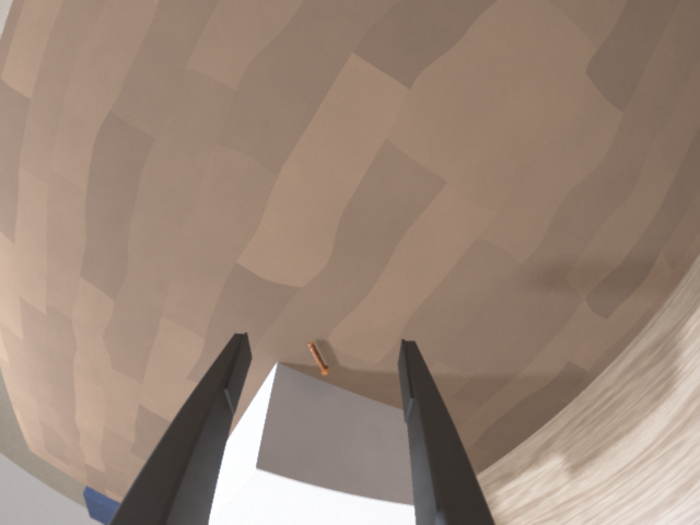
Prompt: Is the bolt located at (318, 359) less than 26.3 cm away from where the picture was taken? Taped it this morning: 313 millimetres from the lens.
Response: no

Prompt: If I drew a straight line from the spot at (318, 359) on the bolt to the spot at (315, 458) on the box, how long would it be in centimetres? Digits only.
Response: 9.3

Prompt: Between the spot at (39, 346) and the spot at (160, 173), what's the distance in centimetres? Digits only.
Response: 33.7

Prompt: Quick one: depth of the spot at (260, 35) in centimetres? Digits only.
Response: 19.5

